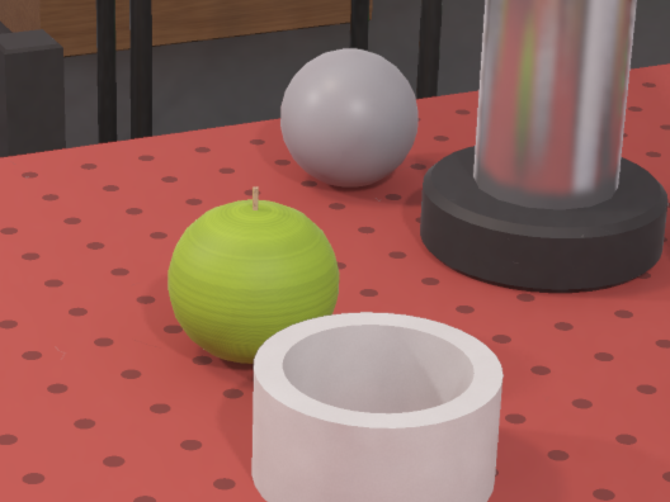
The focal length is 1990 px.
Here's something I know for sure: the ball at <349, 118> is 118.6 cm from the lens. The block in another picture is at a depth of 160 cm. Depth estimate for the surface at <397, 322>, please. It's 94.2 cm away.
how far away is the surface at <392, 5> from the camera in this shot 431.5 cm from the camera.
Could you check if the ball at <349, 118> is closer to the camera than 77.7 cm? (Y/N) N
